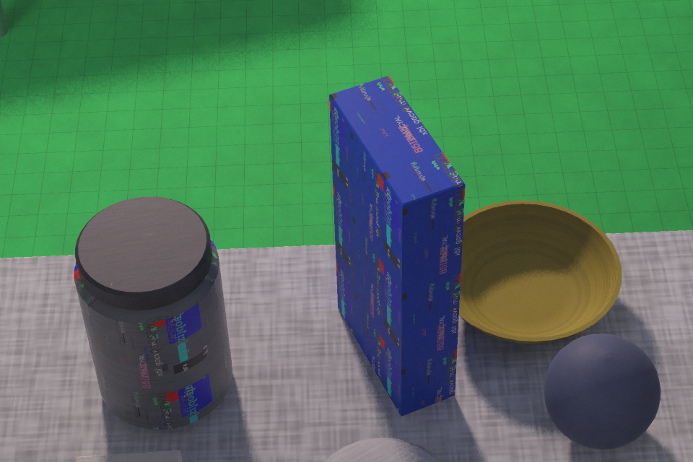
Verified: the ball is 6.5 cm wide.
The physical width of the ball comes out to 6.5 cm.
